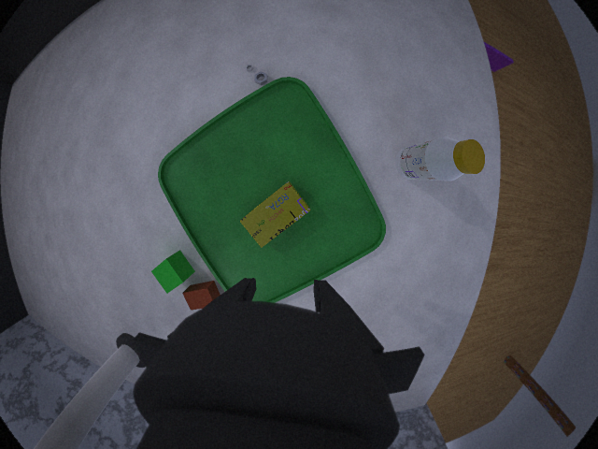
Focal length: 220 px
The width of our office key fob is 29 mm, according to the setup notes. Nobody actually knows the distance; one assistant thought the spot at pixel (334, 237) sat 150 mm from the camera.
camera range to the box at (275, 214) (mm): 255
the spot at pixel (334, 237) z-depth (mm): 283
